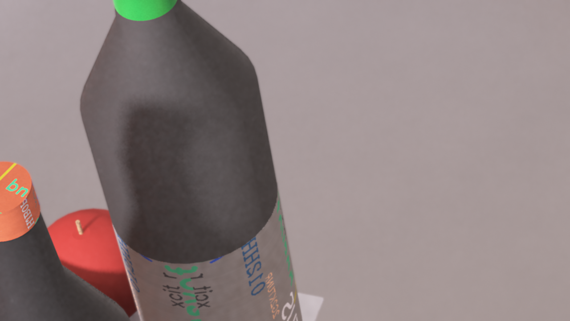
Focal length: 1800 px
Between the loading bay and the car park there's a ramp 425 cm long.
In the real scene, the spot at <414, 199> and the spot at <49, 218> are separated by 40 cm, point to point.
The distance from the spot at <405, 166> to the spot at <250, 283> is 104 cm.
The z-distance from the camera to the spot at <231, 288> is 92 cm.
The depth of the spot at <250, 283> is 93 cm.
